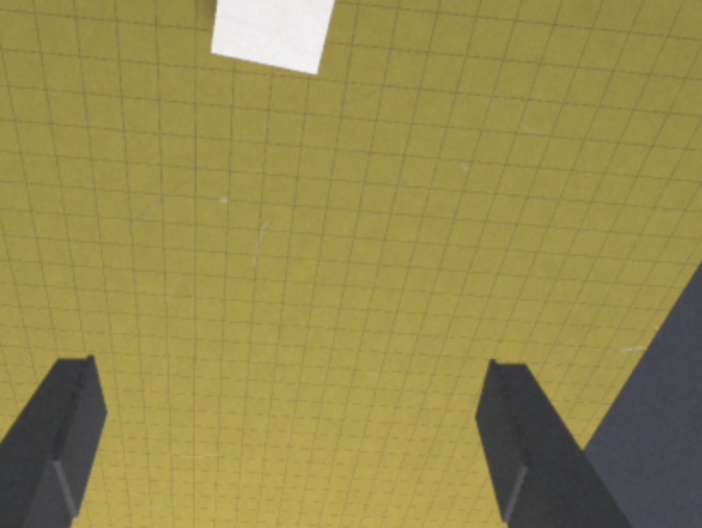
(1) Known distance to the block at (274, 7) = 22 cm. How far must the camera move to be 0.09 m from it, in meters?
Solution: It works out to 0.13 m.
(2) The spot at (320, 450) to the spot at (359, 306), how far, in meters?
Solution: Taking depth into account, the spot at (320, 450) and the spot at (359, 306) are 0.11 m apart.
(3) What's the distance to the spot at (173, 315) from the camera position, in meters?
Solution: In camera coordinates, the spot at (173, 315) has a depth of 0.316 m.
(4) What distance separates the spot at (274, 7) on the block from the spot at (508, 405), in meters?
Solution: The straight-line distance between the spot at (274, 7) on the block and the spot at (508, 405) is 0.143 m.
